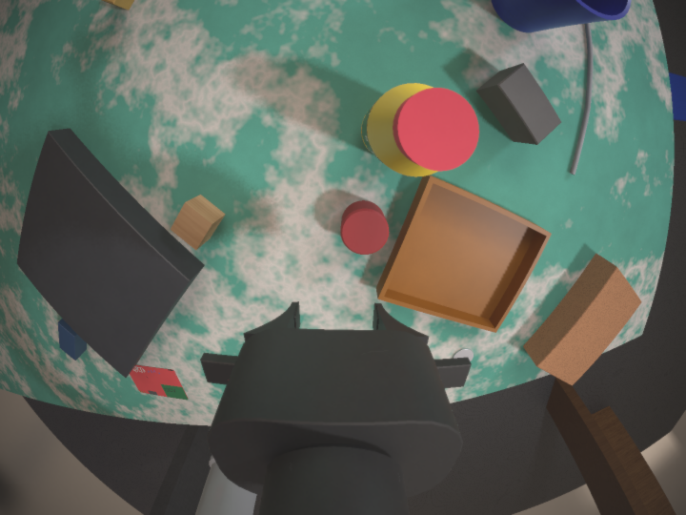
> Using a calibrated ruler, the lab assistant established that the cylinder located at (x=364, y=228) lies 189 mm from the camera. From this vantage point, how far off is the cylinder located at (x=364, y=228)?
189 mm
